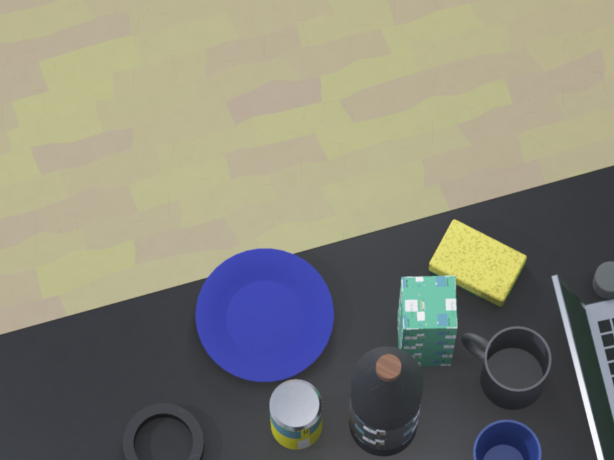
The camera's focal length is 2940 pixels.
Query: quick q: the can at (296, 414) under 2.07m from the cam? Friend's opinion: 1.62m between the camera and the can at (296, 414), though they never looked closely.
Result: no
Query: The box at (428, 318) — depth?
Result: 3.61m
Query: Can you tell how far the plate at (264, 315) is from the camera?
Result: 3.82m
